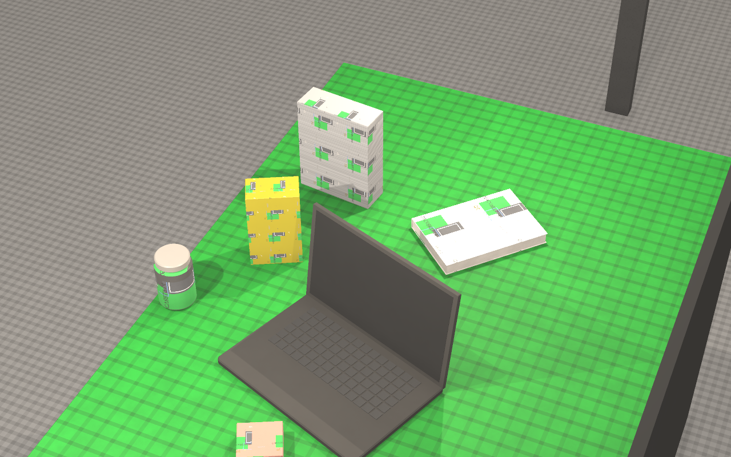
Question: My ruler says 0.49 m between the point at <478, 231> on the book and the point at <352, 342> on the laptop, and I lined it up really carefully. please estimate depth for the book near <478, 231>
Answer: 3.18 m

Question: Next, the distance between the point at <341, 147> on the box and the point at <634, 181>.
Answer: 0.81 m

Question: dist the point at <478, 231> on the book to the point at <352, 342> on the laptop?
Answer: 0.49 m

